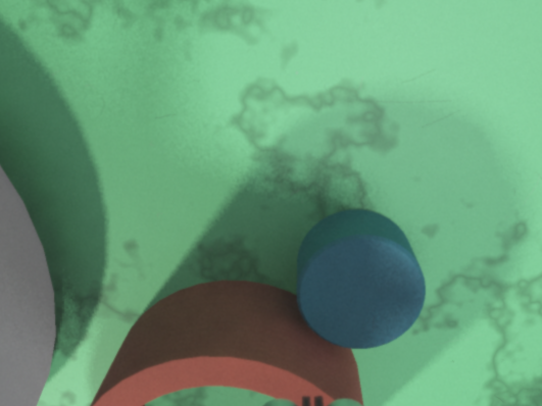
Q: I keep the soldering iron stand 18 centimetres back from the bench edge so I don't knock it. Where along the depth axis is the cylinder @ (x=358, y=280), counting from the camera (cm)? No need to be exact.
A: Around 18 centimetres
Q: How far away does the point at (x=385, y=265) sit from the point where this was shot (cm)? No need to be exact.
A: Around 18 centimetres
